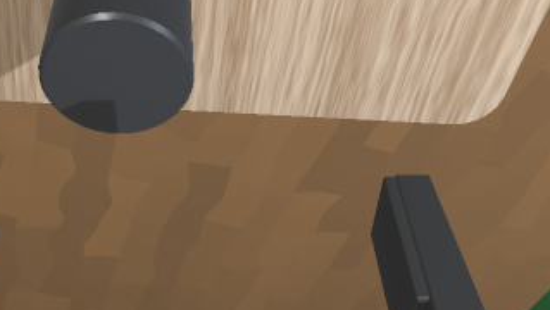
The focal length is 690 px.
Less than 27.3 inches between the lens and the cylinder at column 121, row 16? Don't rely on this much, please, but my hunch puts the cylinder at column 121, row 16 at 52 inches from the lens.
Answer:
yep
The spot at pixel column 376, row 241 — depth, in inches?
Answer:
5.4 inches
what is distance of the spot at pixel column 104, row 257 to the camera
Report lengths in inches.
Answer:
15.3 inches
